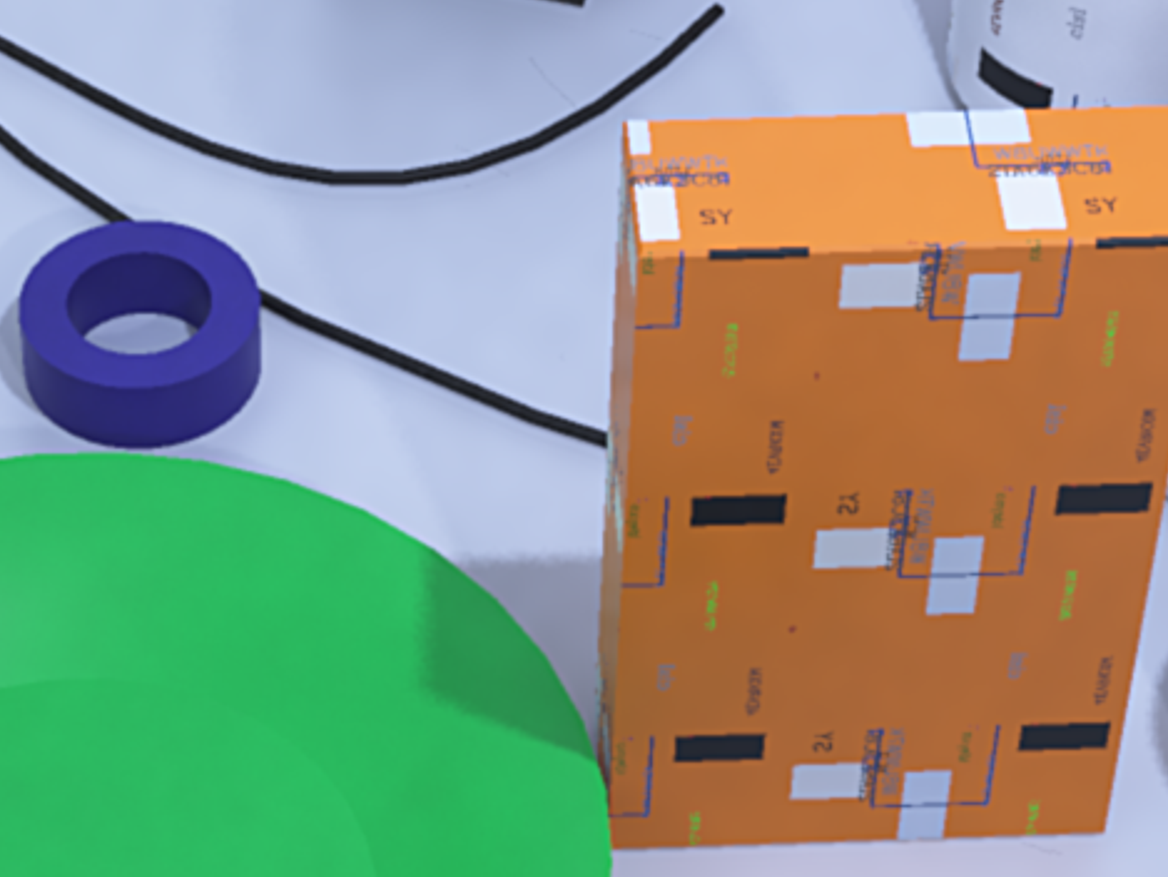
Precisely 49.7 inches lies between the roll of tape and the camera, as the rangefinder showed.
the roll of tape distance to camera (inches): 49.7
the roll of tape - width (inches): 2.7
